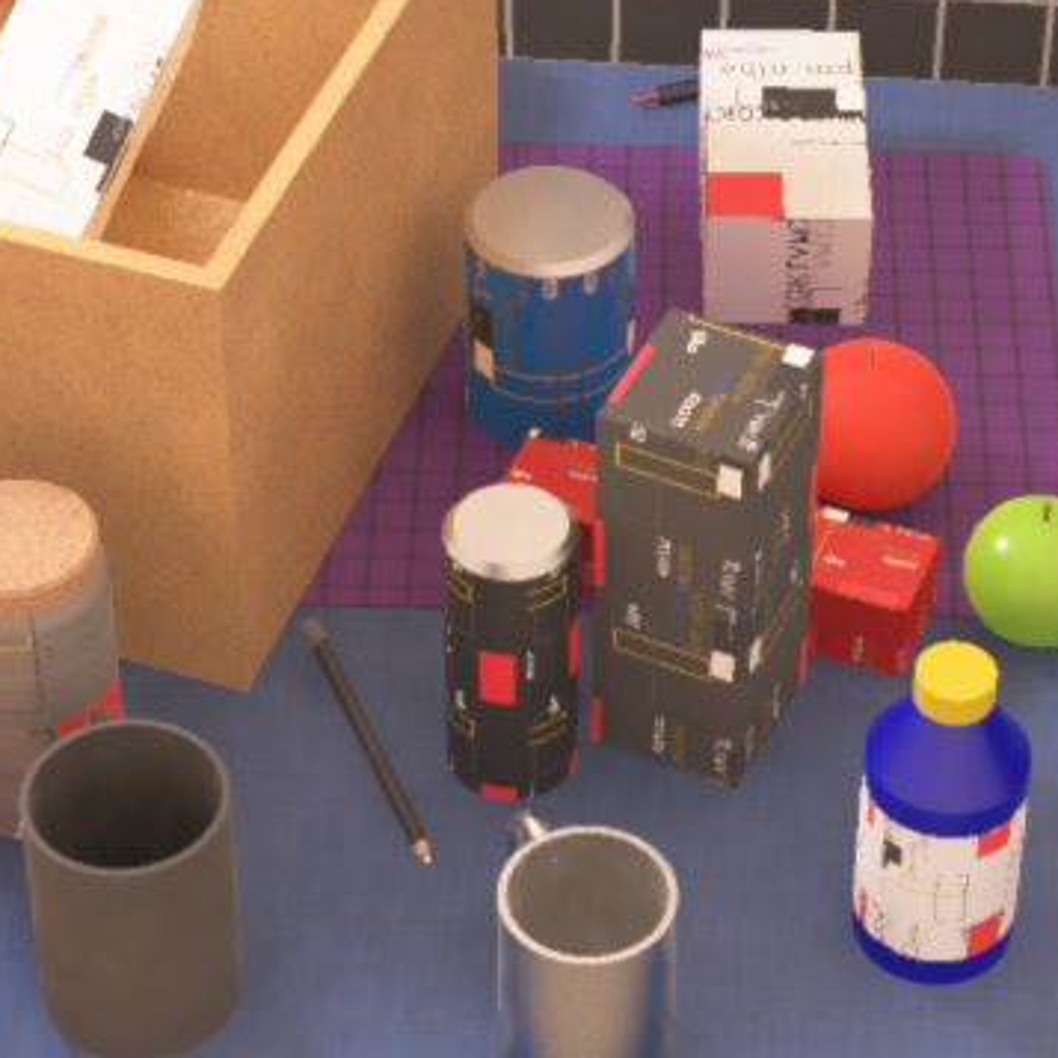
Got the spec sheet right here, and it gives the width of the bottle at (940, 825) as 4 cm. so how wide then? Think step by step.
True size = 4.0 cm (your figure)
There's nothing to calculate: the width is 4.0 cm.
